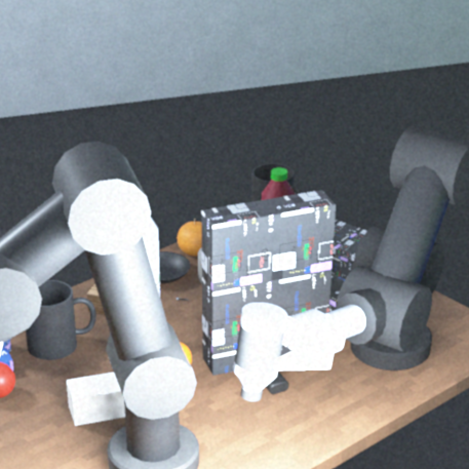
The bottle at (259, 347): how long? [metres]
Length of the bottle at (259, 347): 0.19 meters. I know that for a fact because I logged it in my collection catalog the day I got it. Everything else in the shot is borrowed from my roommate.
0.19 meters.
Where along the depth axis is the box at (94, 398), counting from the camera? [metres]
~2.67 meters.
